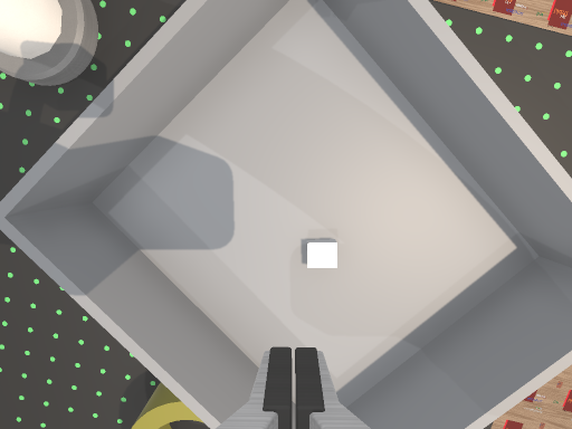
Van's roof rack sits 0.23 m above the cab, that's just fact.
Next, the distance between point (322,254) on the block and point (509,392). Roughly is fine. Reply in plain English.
They're about 0.15 m apart.
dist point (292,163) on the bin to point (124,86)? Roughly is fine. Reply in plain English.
Roughly 0.13 m in a straight line.
